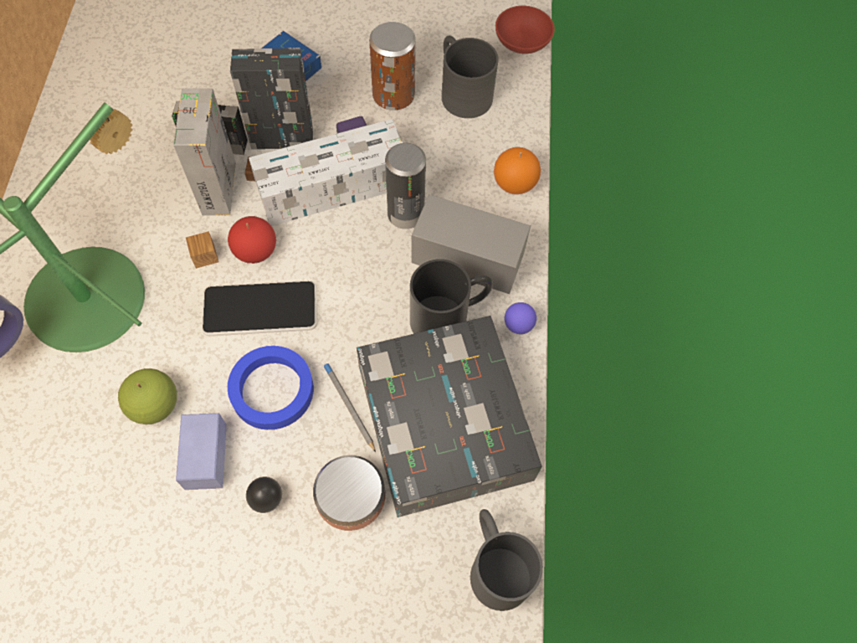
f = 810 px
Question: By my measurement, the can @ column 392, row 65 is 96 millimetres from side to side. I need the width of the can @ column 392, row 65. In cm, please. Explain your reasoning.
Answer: Actual span = 9.6 cm (from the question)
Answer: 9.6 cm
